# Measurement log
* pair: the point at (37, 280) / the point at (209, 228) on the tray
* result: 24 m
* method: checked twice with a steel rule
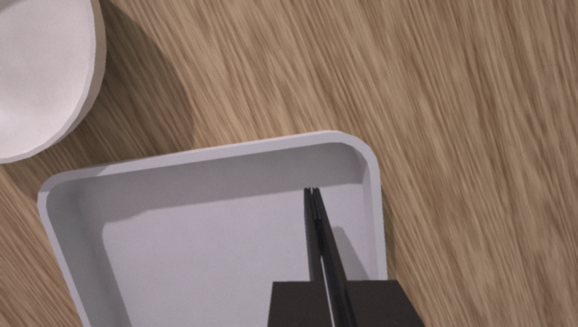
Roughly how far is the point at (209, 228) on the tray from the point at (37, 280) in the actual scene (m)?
I think there's been a mix-up: it looks like 0.165 m, not 24 m.
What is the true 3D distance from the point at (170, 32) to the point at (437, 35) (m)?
about 0.175 m
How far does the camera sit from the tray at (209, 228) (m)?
about 0.175 m
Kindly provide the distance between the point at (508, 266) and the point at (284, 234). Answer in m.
about 0.177 m
